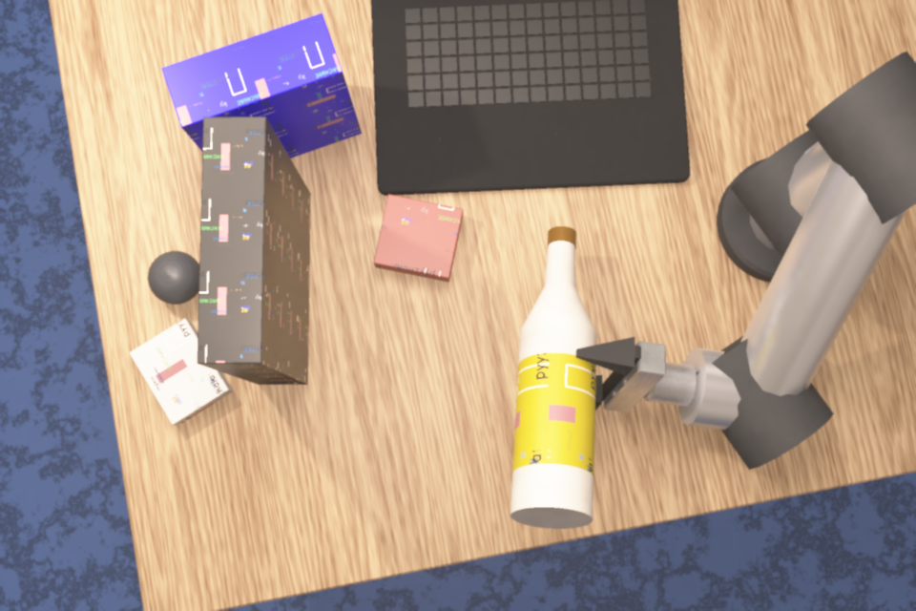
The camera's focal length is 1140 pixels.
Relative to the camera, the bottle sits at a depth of 1.063 m.
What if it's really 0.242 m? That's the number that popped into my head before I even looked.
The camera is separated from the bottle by 1.063 m.
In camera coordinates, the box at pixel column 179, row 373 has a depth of 1.187 m.
